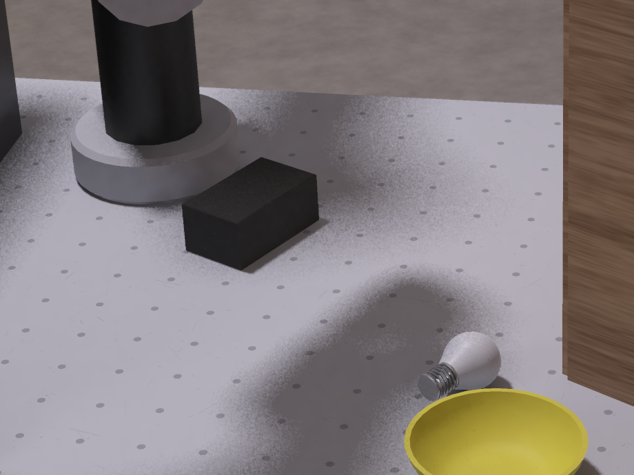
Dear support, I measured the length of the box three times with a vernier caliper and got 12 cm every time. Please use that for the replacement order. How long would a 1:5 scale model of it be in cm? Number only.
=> 2.4
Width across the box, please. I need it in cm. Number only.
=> 7.2
